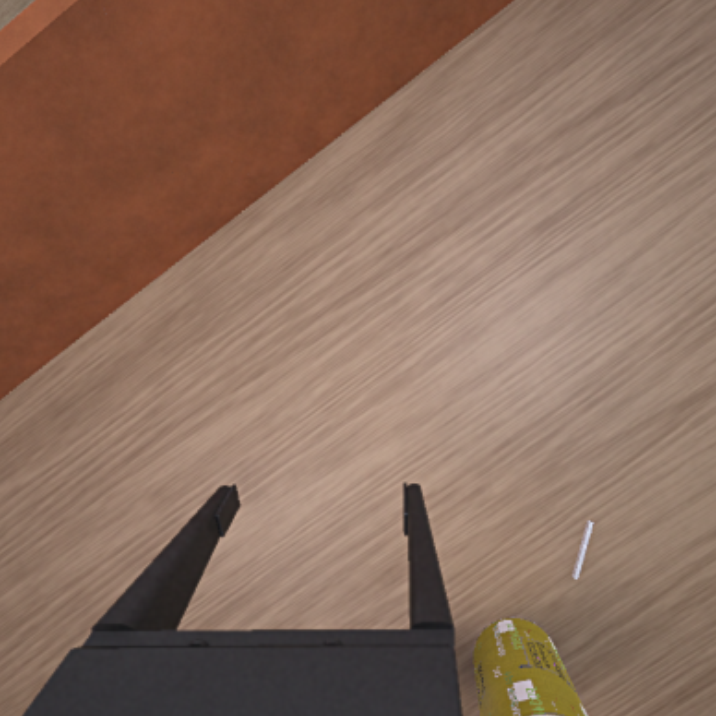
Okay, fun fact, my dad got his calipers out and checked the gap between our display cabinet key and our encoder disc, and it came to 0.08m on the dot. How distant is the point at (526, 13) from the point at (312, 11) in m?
Roughly 0.18m in a straight line.
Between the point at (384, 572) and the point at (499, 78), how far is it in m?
My estimate is 0.43m.
